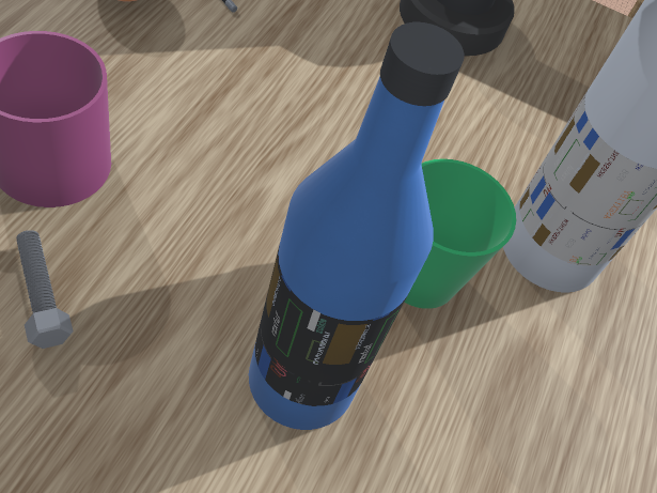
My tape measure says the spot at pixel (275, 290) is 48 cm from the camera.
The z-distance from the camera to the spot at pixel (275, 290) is 48 cm.
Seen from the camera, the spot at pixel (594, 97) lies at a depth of 58 cm.
